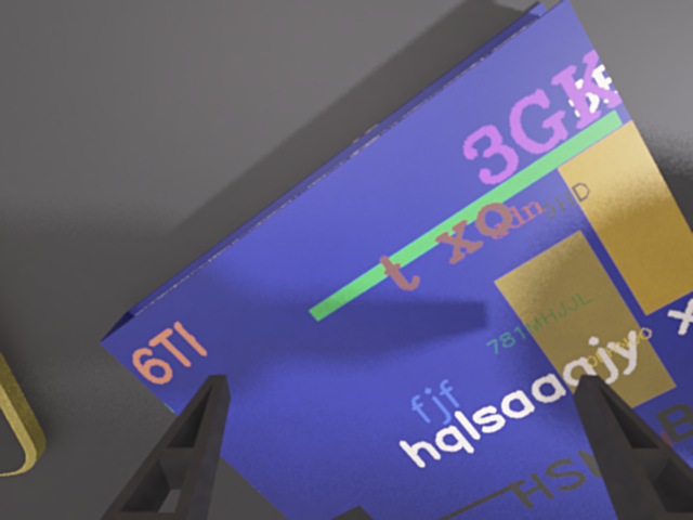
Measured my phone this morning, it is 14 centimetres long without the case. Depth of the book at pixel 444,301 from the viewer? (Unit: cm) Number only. 11.7
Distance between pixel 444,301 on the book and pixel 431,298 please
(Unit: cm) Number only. 0.3
